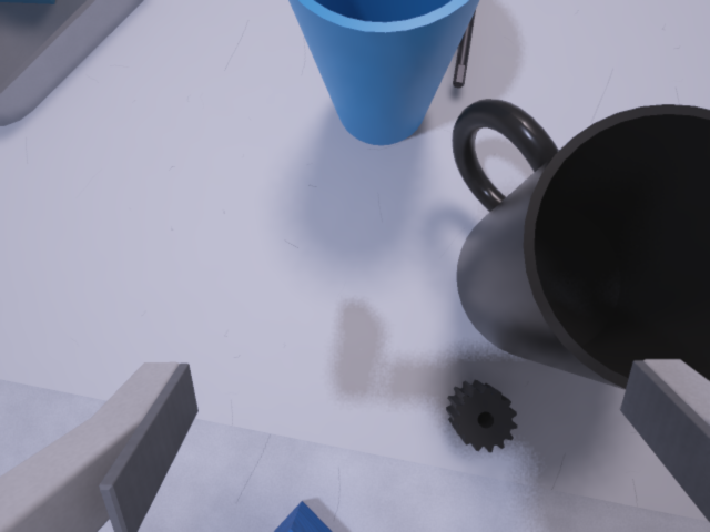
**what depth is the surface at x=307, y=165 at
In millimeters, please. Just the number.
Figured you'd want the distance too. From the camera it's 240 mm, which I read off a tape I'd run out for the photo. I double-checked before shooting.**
240

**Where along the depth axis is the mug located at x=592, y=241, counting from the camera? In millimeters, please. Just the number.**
223

